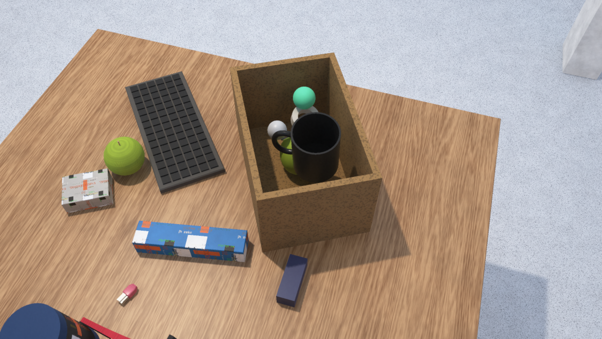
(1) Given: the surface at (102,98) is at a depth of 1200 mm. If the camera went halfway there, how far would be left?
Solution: Going by the figure you gave, it's 600 mm.
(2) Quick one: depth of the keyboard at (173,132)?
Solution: The camera is 1117 mm from the keyboard at (173,132).
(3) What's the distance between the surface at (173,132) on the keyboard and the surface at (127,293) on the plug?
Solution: Straight line: 365 mm.
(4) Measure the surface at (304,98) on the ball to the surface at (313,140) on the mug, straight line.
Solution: It comes to 85 mm.
